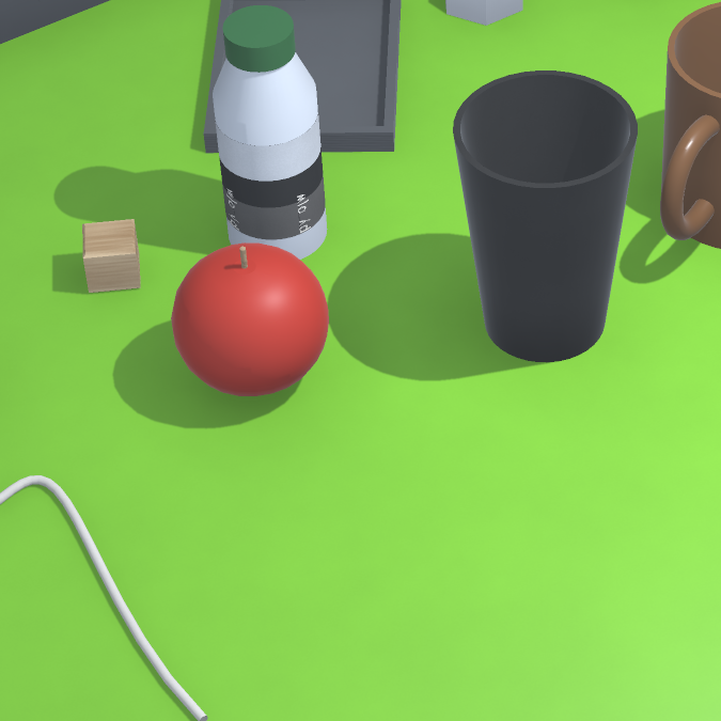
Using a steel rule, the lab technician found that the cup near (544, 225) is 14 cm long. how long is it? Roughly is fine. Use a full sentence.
The longest visible dimension of the cup near (544, 225) is 14 cm.
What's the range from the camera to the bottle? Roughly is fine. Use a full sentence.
The bottle has a depth from the camera of 122 cm.
